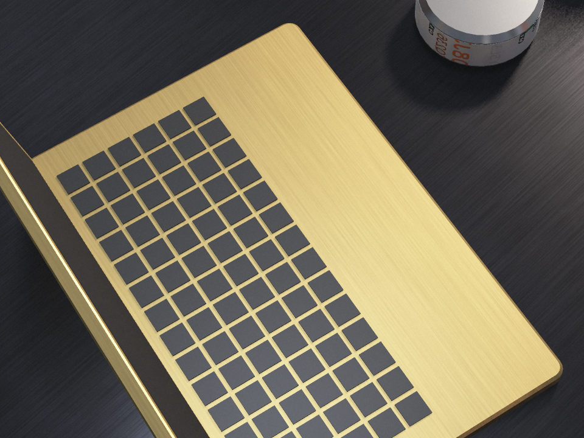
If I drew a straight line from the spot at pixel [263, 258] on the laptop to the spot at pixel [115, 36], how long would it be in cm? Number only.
20.7
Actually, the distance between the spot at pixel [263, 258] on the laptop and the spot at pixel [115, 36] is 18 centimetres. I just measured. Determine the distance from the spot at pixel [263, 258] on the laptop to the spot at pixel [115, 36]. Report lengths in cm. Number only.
18
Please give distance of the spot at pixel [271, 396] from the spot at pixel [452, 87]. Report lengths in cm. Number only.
22.2
